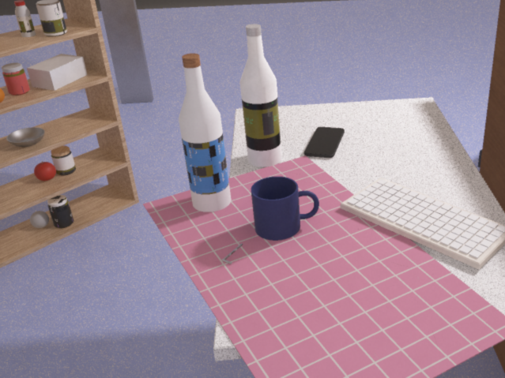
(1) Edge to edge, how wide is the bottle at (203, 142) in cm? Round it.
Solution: 7 cm
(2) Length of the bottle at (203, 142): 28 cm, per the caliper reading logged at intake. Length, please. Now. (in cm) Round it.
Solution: 28 cm
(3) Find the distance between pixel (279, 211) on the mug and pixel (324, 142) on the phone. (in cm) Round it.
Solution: 35 cm
